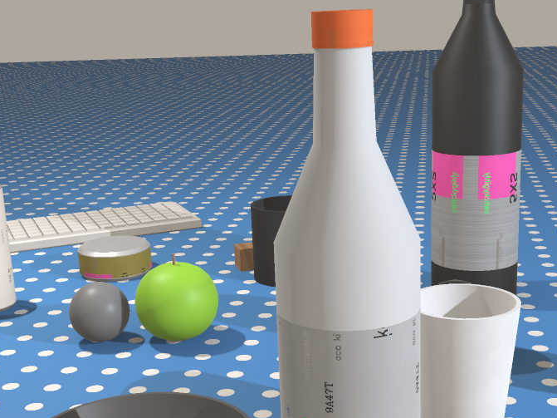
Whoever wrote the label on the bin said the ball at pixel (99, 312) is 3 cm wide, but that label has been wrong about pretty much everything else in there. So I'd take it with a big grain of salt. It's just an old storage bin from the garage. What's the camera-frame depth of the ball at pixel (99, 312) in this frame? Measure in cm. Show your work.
Actual size ~ 5.5 cm
Opposite edges: (69, 311), (129, 311)
Size in the image = 129 - 69 = 60 px
Focal length ~ 920 px
Distance = focal length * actual size / size in the image = 920 * 5.5 / 60 = 84.3 cm
